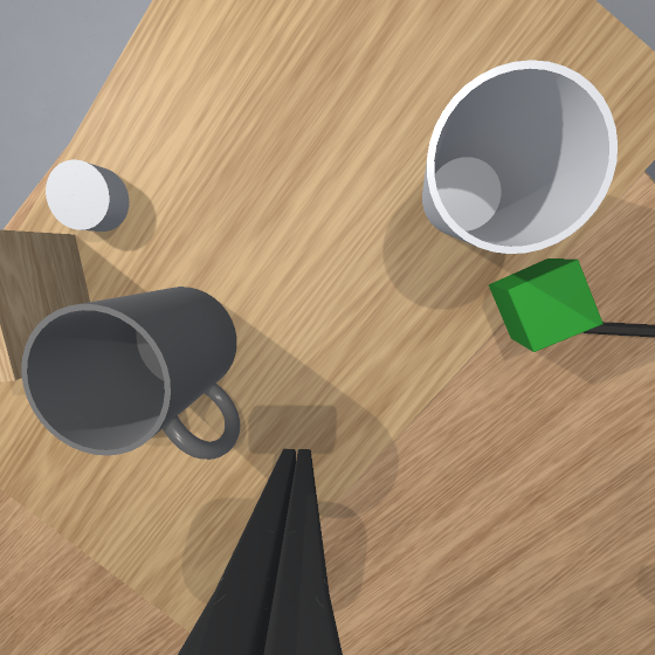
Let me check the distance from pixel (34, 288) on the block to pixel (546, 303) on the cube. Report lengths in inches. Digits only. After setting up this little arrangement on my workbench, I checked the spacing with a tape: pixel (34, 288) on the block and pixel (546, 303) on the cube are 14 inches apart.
14

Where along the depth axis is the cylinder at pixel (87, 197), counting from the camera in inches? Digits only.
12

